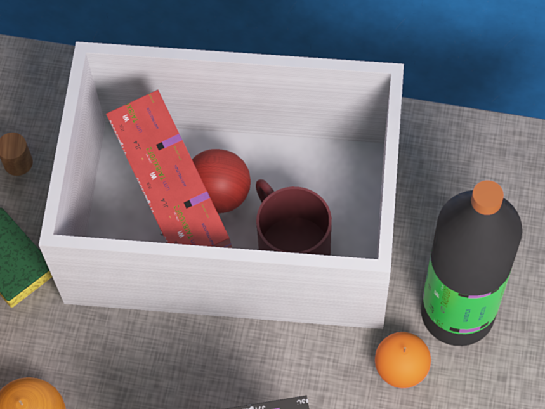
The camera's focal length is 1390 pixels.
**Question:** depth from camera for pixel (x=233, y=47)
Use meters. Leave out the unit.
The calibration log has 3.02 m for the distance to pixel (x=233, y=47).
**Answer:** 3.02

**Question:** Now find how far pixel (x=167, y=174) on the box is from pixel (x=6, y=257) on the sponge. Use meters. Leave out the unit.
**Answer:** 0.31

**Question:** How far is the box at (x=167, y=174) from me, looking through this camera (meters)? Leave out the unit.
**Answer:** 2.02

